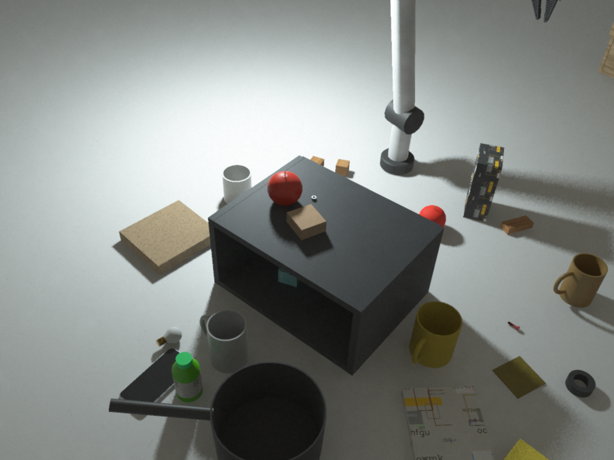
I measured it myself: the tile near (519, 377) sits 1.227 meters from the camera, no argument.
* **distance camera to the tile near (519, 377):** 1.227 meters
